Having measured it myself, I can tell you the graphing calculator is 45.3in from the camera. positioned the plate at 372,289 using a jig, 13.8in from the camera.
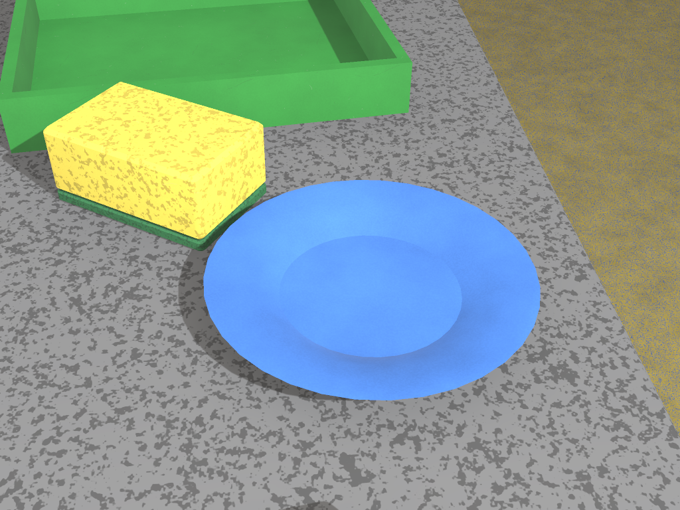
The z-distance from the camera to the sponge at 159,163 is 14.1in.
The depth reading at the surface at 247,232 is 14.4in.
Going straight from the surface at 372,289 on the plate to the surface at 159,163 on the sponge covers 4.3in.
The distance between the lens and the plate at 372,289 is 13.8in.
